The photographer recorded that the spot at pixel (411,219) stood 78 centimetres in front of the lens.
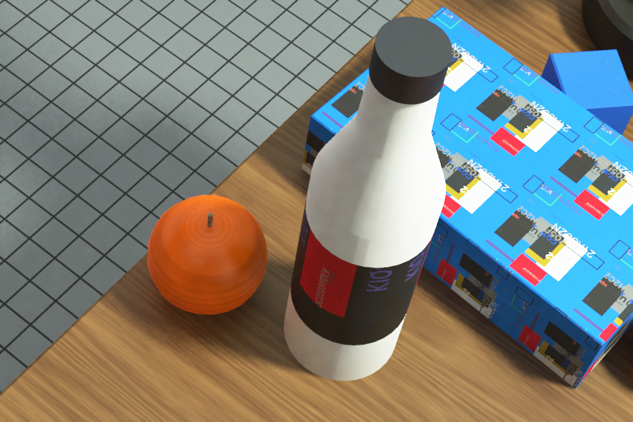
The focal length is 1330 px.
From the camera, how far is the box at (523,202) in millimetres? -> 956 mm
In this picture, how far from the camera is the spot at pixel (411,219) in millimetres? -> 780 mm
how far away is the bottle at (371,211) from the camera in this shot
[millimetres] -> 771 mm
